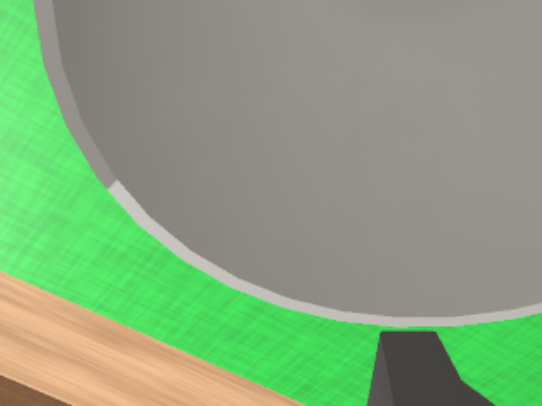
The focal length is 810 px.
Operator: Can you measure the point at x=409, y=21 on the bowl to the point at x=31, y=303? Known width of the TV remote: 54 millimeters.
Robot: 144 millimeters
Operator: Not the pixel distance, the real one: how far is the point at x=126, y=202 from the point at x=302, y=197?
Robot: 49 millimeters
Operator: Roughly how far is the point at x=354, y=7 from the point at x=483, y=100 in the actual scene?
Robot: 38 millimeters
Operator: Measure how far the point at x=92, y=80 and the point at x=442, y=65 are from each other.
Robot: 90 millimeters
